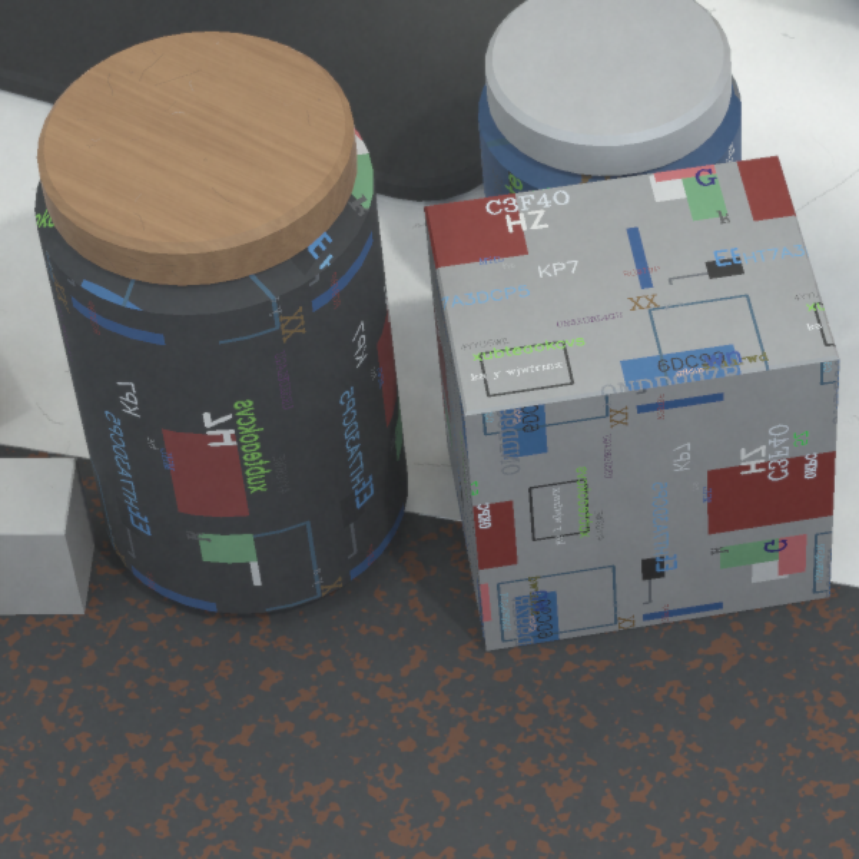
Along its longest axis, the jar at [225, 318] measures 16.1 cm.
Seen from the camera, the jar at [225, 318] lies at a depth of 79.4 cm.
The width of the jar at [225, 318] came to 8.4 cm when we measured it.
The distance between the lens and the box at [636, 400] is 80.9 cm.
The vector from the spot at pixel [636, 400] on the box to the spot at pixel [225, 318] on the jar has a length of 10.4 cm.
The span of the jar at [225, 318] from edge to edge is 8.4 cm.
